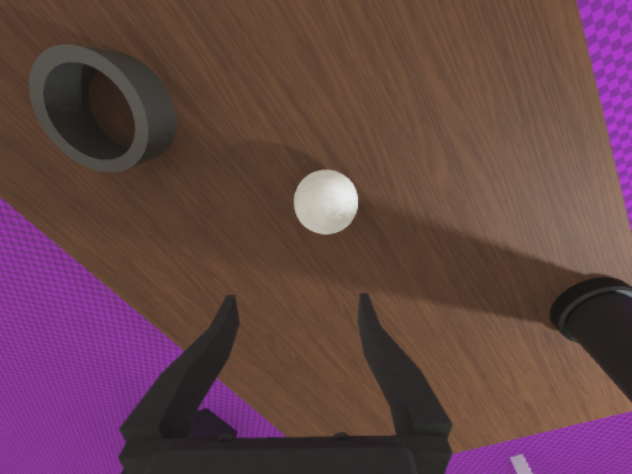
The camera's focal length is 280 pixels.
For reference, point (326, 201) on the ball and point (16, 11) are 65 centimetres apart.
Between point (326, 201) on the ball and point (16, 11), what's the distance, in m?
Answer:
0.65 meters
